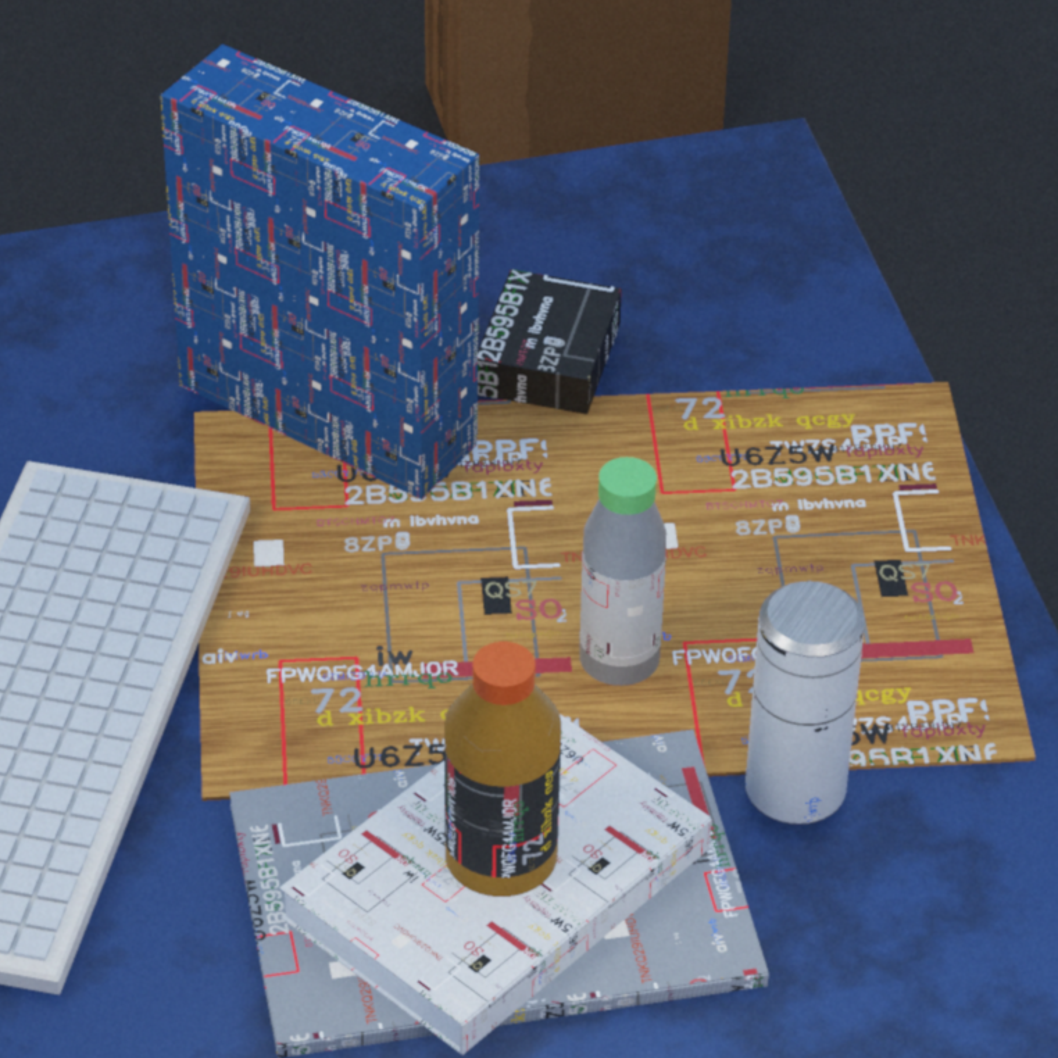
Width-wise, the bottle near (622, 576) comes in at 0.04 m.
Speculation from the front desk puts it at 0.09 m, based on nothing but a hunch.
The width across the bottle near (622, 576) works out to 0.04 m.
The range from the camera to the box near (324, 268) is 2.06 m.
